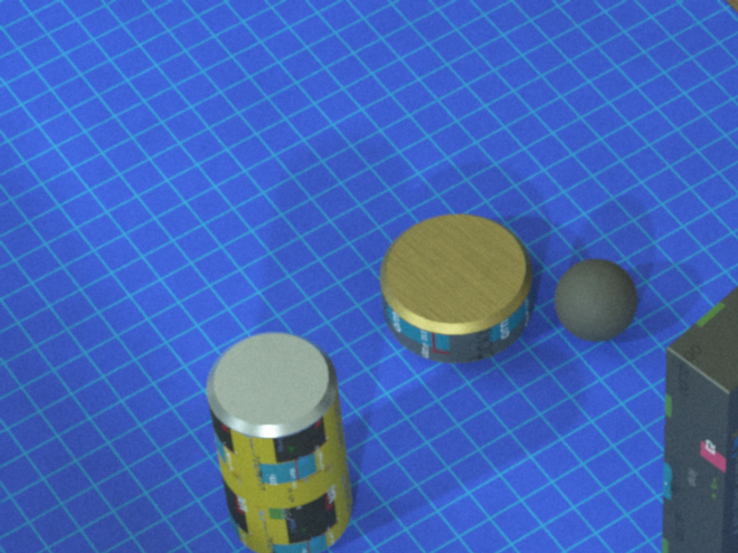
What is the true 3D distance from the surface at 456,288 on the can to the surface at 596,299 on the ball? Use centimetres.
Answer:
About 8 cm
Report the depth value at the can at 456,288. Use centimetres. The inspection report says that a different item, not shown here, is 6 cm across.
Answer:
About 169 cm
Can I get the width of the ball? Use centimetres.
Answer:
About 5 cm
